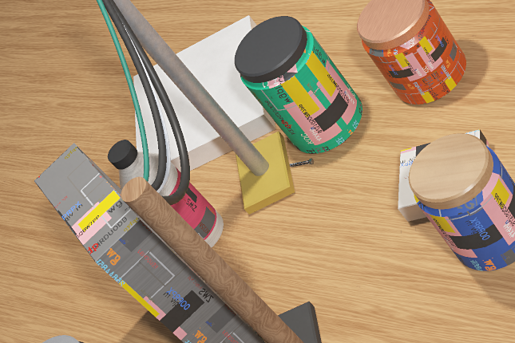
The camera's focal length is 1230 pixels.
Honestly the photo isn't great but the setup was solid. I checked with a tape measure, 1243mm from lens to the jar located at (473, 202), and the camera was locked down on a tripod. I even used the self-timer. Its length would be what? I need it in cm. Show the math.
Depth = 124.3 cm (as stated)
Edges: (432, 142), (512, 262)
Size in the image = sqrt((512 - 432)**2 + (262 - 142)**2) = 144 px
Actual size = depth * size in the image / focal length = 124.3 * 144 / 1230 = 14.6 cm
